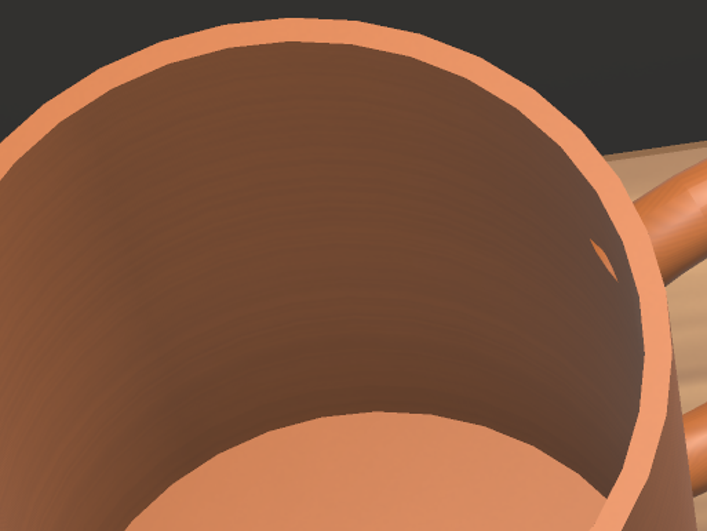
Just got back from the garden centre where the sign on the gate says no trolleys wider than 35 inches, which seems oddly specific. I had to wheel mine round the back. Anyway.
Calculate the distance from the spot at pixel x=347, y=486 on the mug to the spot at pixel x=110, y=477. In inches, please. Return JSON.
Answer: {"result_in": 1.3}
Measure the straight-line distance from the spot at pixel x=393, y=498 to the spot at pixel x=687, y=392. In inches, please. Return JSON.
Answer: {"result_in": 1.6}
